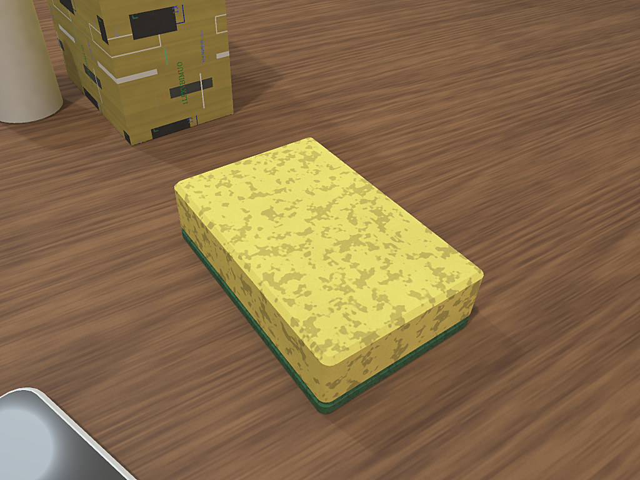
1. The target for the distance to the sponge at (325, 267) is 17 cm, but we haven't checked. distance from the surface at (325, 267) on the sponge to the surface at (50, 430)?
10.3 cm
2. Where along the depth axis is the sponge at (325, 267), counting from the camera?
19.5 cm
